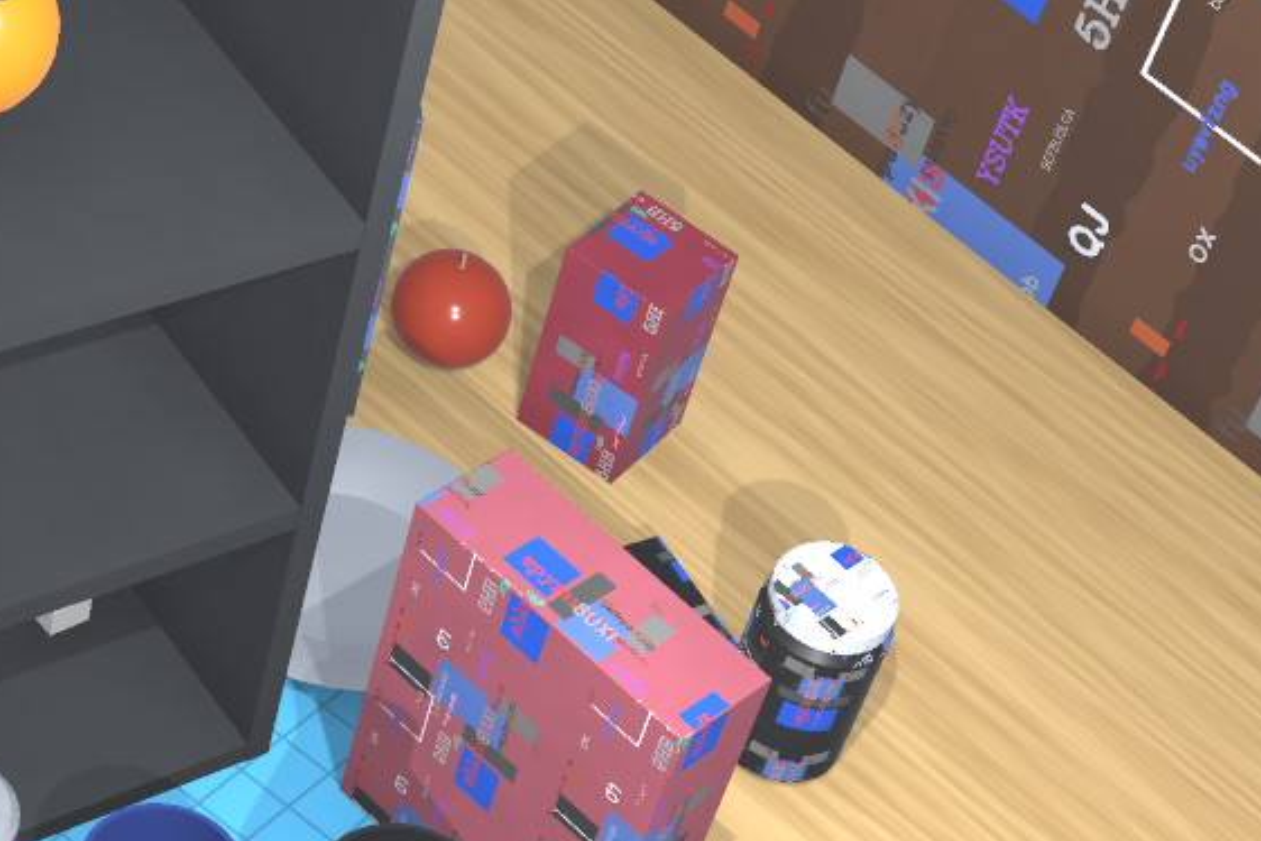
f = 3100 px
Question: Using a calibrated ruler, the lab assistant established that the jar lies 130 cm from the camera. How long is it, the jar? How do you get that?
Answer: Depth = 130.0 cm (given)
Endpoints: (756, 772), (854, 550)
Size in pixels = √((854 - 756)² + (772 - 550)²) = 243 px
Physical size = depth × size in pixels / focal length = 130.0 × 243 / 3100 = 10.2 cm
